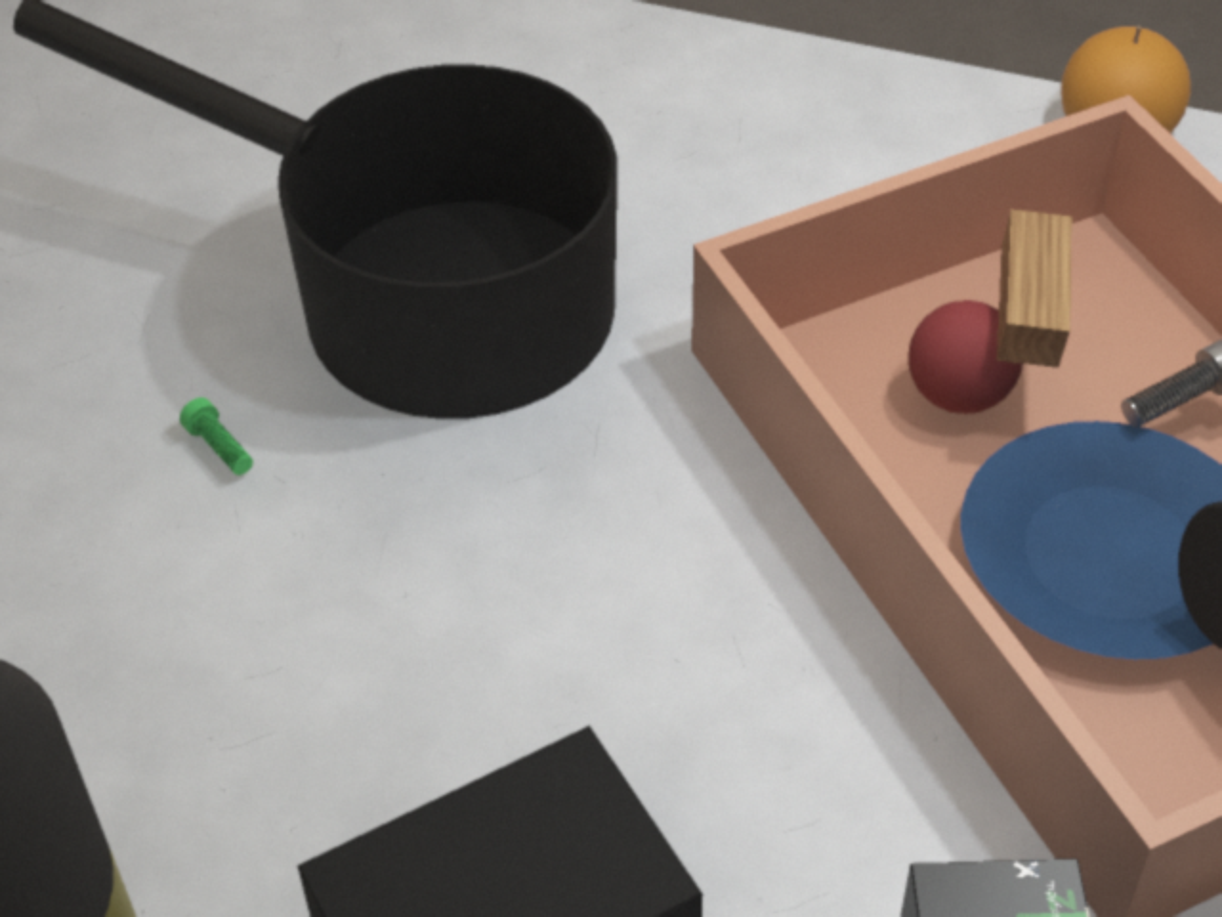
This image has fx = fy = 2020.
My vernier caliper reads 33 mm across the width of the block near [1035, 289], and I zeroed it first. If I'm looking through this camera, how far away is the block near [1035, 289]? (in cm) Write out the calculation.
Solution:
True span: about 3.3 cm (from the question)
Endpoints: (1001, 287), (1070, 290)
Apparent span = sqrt((1070 - 1001)^2 + (290 - 287)^2) = 69 px
Distance = focal length * true span / apparent span = 2020 * 3.3 / 69 = 96.6 cm
